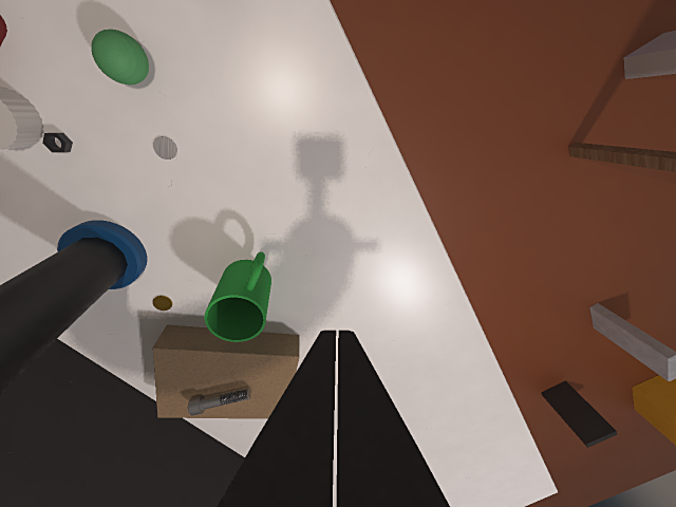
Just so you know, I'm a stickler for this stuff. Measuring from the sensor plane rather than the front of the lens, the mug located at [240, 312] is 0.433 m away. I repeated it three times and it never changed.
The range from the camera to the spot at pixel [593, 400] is 2.182 m.
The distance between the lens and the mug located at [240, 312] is 0.433 m.
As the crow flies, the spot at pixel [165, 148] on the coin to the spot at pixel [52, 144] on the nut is 0.123 m.
